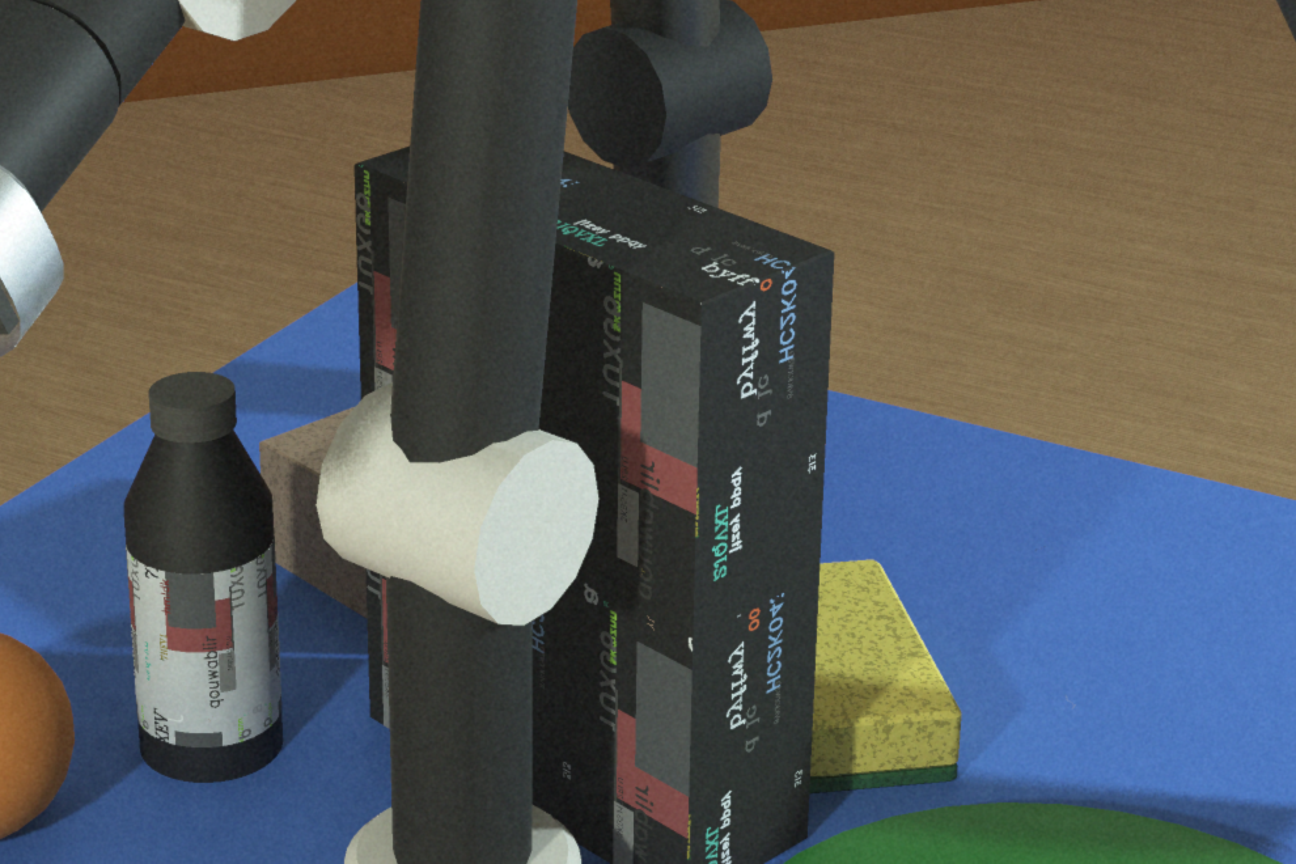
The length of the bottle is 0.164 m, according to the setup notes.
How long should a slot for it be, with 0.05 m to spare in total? 0.214 m
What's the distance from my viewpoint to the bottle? 1.061 m
